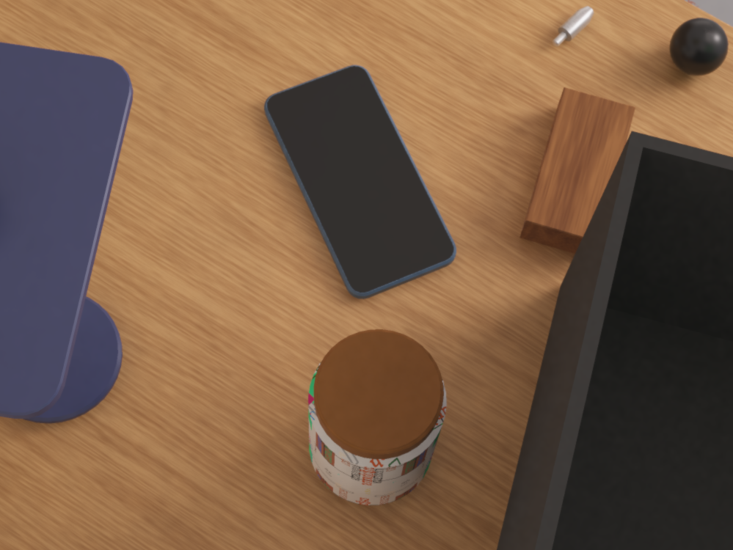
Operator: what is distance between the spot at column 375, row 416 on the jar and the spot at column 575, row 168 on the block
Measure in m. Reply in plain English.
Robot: That's roughly 0.258 m.
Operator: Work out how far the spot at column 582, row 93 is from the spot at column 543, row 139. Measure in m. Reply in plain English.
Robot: I'd say 0.042 m.
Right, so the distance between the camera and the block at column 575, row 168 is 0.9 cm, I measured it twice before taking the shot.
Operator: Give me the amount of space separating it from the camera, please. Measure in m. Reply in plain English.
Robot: 0.9 cm can't be right. It looks like about 0.904 m.
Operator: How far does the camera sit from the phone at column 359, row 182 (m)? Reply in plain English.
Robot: The depth is 0.917 m.
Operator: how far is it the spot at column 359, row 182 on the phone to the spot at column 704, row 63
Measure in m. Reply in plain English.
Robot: Roughly 0.25 m.
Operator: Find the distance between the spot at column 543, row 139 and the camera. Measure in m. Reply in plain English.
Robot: The spot at column 543, row 139 sits about 0.943 m away.
